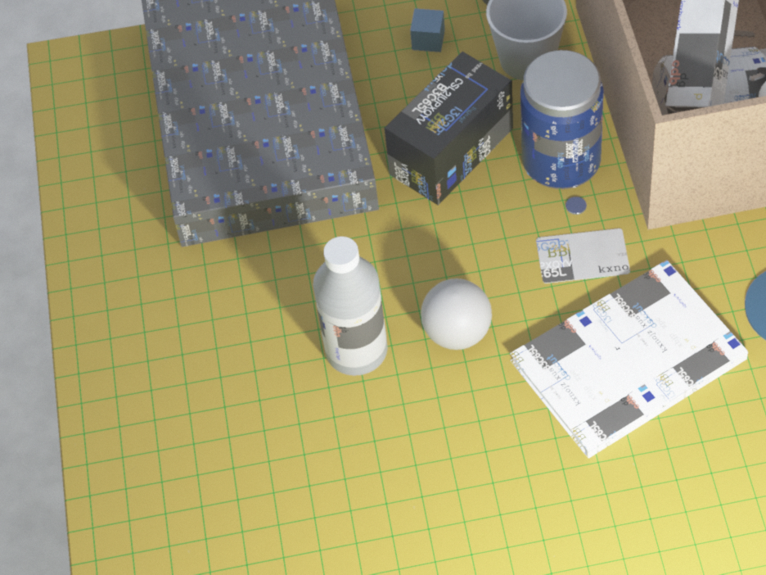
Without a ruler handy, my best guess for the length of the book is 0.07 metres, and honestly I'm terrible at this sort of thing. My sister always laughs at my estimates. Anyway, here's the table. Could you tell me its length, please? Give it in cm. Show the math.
Depth ≈ 180.3 cm
Opposite edges: (547, 406), (707, 306)
Span in the image = √((707 - 547)² + (406 - 306)²) = 189 px
Focal length ≈ 1920 px
True span = depth · span in the image / focal length = 180.3 · 189 / 1920 = 17.7 cm
